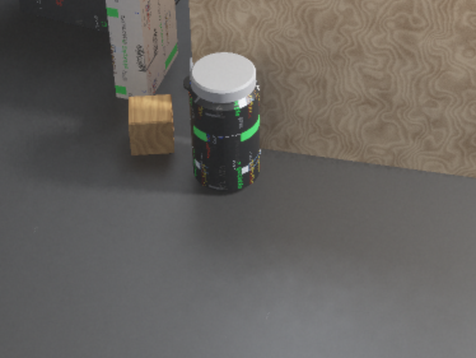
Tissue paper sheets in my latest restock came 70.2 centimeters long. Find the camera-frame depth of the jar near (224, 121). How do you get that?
True size ≈ 13.4 cm
Edges: (224, 52), (224, 191)
Size in pixels = 191 - 52 = 139 px
Focal length ≈ 1140 px
Distance from the camera = focal length × true size / size in pixels = 1140 × 13.4 / 139 = 109.9 cm
